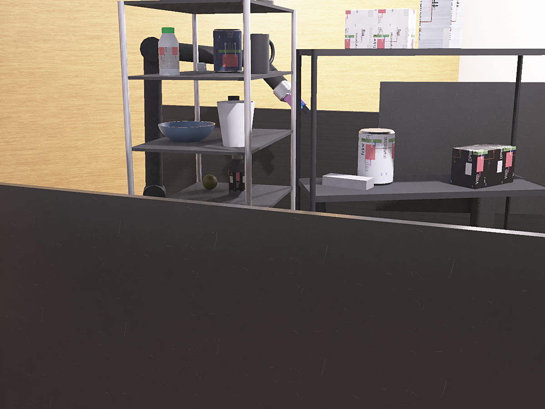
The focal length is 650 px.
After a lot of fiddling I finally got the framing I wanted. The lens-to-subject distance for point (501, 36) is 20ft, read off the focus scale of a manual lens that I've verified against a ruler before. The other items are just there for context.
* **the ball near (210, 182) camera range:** 7.8ft.
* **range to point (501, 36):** 20ft.
